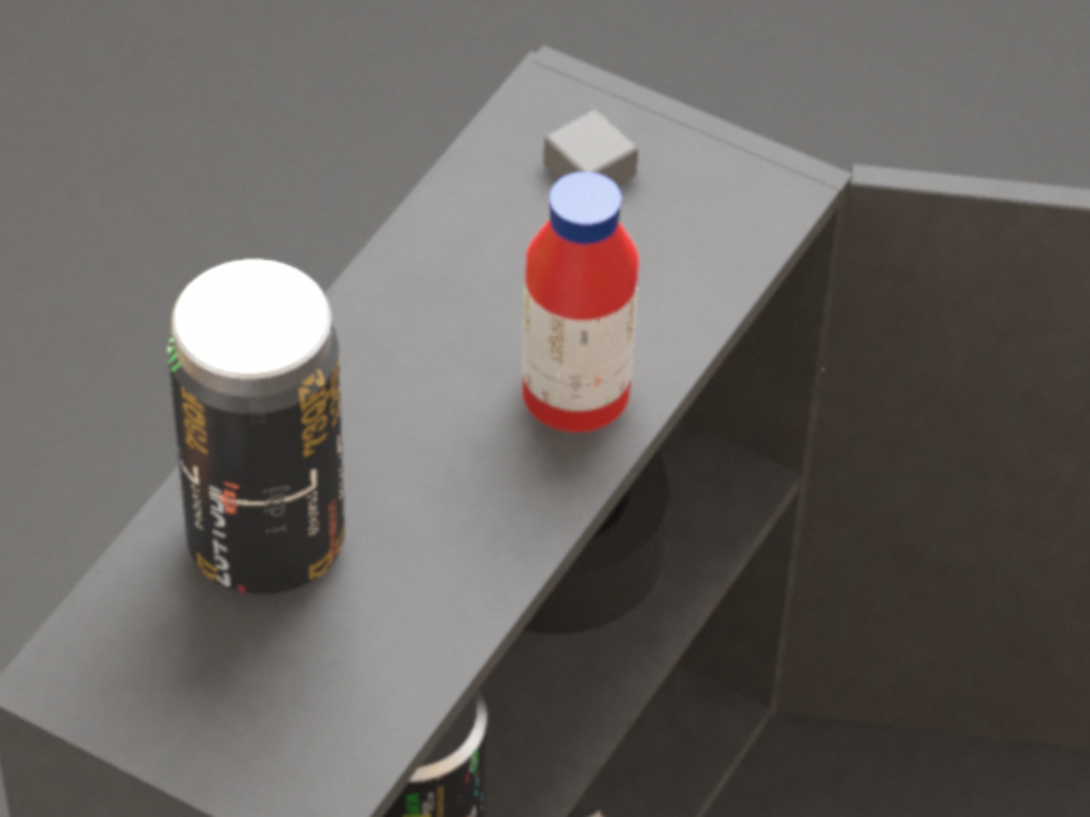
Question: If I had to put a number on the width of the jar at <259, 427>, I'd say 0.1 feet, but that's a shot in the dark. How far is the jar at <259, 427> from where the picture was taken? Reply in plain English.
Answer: The depth is 4.5 feet.

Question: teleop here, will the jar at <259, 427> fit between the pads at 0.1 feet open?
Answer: no

